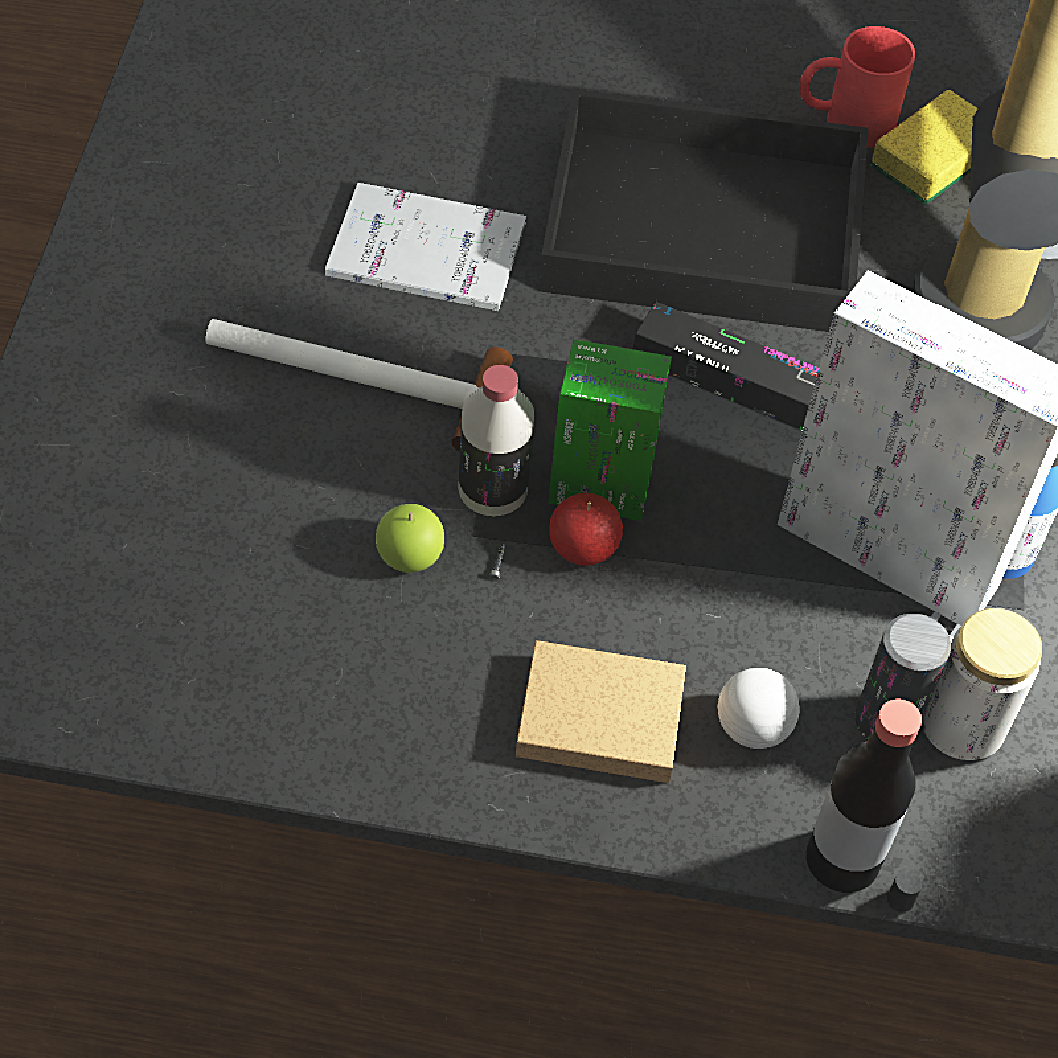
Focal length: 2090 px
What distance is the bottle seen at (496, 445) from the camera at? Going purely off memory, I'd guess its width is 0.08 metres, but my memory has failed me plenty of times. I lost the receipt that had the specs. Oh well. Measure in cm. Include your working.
True size ~ 6.2 cm
Edge pixels: (460, 438), (531, 442)
Apparent size = sqrt((531 - 460)**2 + (442 - 438)**2) = 71 px
Distance = focal length * true size / apparent size = 2090 * 6.2 / 71 = 182.5 cm
